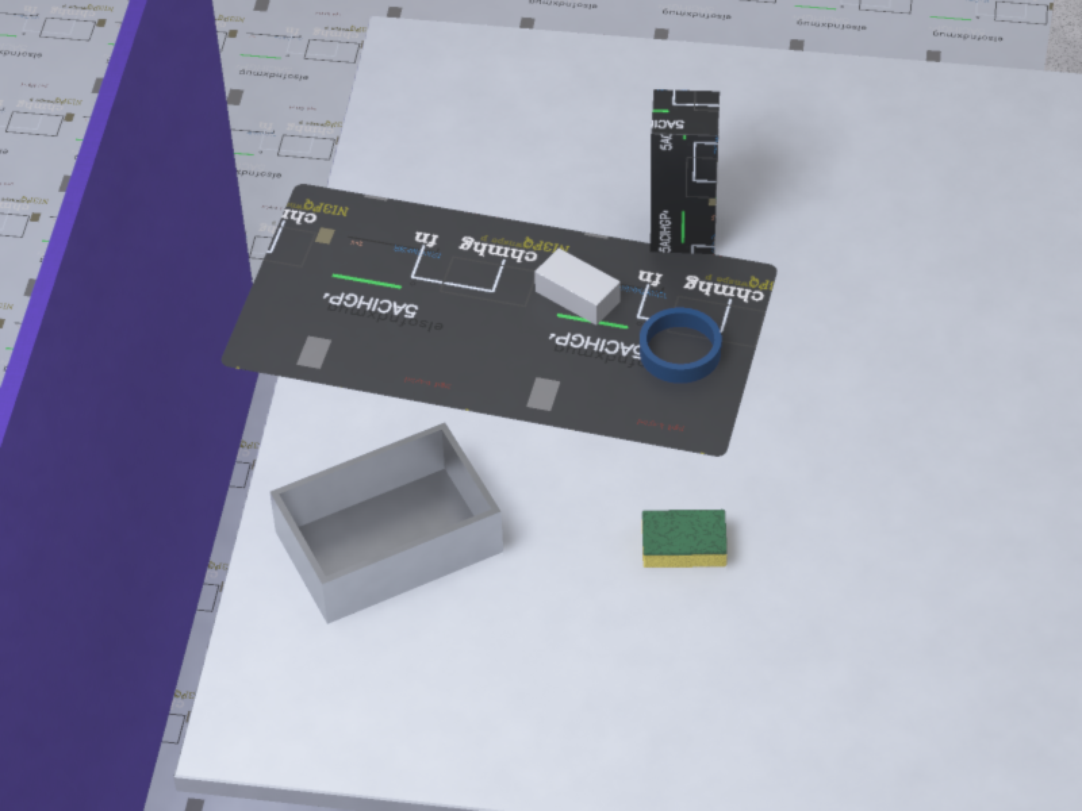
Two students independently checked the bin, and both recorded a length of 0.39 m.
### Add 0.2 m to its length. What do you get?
0.59 m

